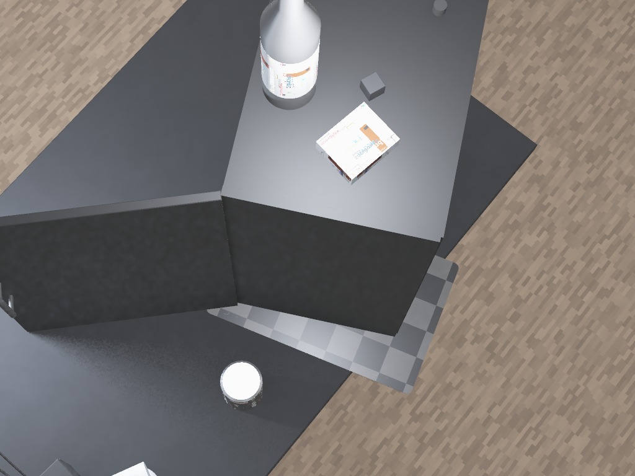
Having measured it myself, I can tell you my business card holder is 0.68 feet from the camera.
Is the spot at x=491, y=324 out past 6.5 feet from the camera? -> yes
